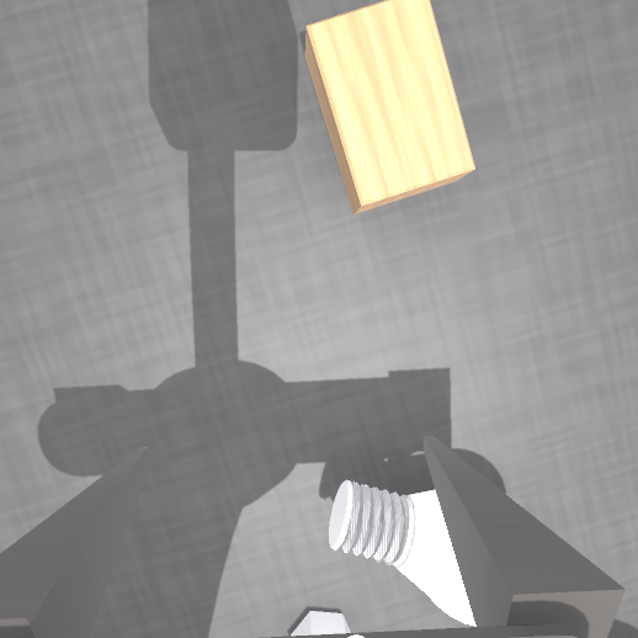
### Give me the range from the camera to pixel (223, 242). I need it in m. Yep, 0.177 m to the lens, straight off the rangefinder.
0.177

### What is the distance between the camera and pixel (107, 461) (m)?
0.183

